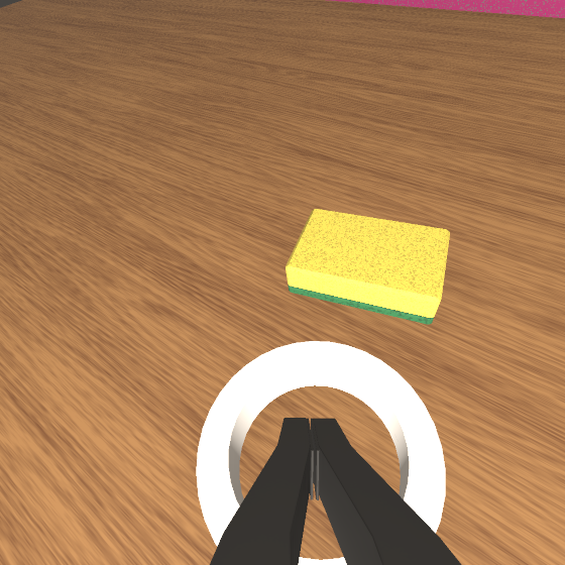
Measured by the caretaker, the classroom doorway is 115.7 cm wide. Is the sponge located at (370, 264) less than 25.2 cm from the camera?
yes

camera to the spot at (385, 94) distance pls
It's 39.5 cm away.

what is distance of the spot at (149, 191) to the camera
It's 32.7 cm away.

